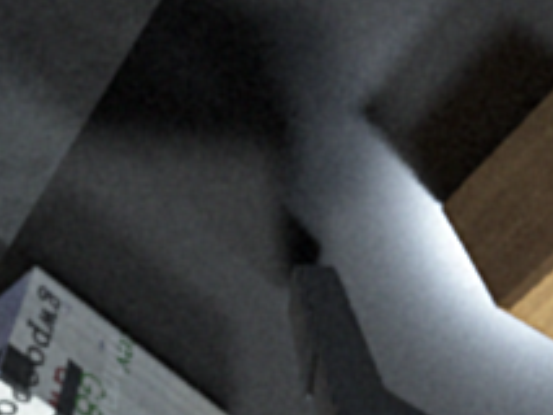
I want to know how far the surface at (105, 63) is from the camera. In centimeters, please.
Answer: 11.6 cm
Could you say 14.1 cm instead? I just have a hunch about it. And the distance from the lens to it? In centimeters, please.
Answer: 11.6 cm
